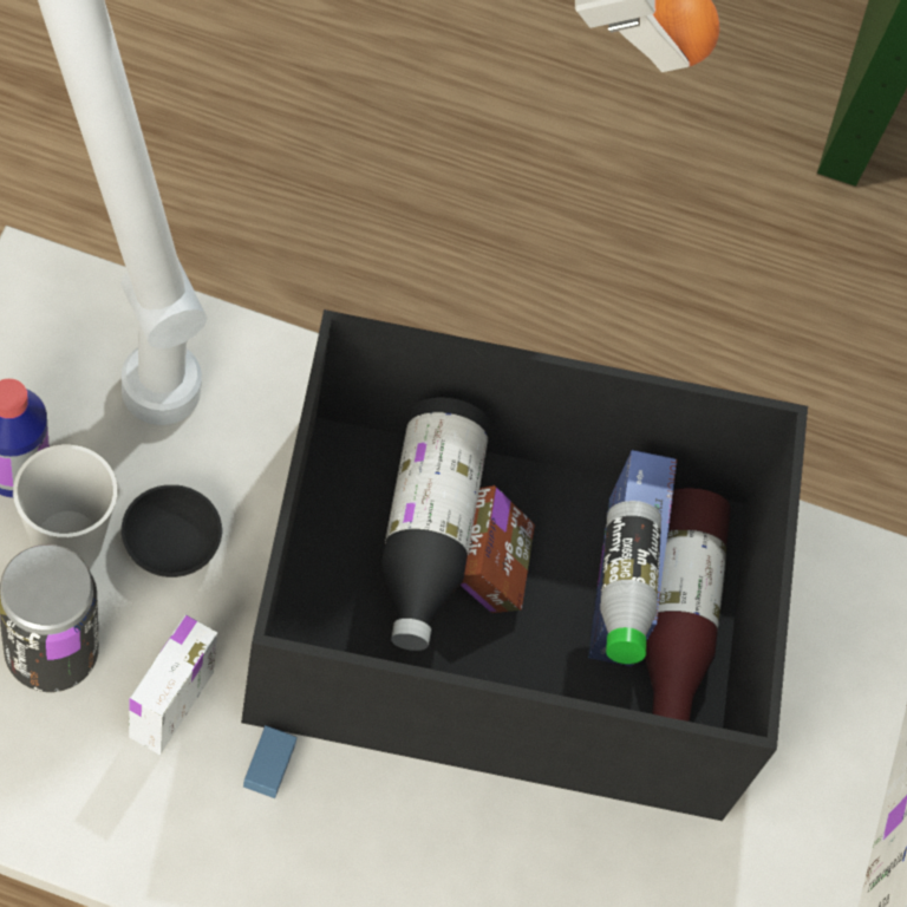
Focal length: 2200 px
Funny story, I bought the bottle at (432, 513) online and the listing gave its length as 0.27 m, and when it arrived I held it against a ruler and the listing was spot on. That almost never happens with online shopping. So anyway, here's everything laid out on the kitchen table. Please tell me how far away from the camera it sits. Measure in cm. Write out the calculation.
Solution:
Physical span = 27.0 cm, as given
Edges: (408, 649), (454, 399)
Apparent span = sqrt((454 - 408)^2 + (649 - 399)^2) = 254 px
Distance = focal length * physical span / apparent span = 2200 * 27.0 / 254 = 233.9 cm
